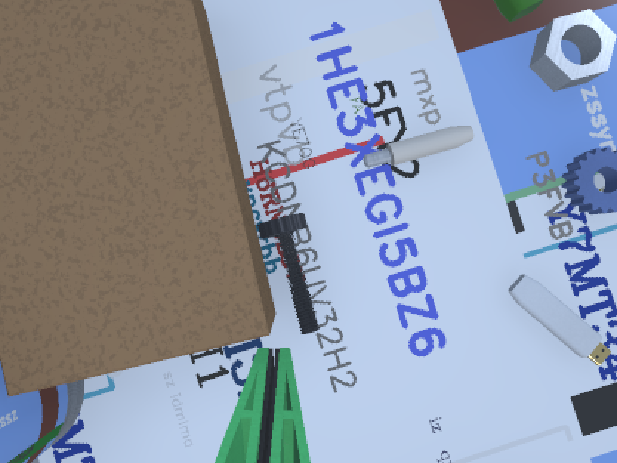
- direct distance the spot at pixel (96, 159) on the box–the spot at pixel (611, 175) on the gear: 20 cm
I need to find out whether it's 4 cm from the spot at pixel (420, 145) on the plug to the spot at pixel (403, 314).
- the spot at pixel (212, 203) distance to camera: 14 cm
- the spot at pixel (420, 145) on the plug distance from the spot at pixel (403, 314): 7 cm
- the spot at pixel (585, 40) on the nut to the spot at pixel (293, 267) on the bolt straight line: 15 cm
